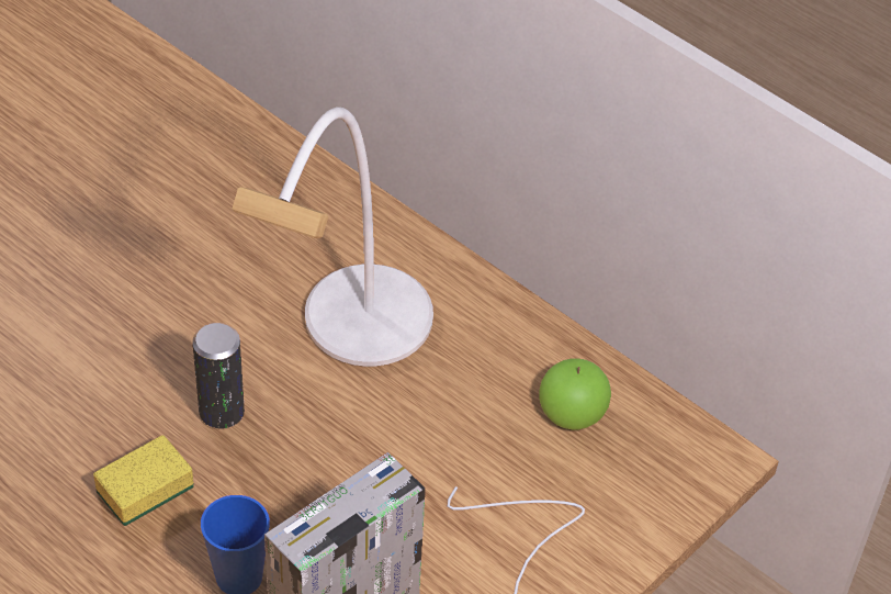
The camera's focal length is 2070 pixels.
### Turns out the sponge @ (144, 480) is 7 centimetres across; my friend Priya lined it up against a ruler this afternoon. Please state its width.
7 centimetres

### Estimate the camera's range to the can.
around 234 centimetres

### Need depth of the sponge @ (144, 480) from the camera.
around 234 centimetres

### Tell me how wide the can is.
around 5 centimetres

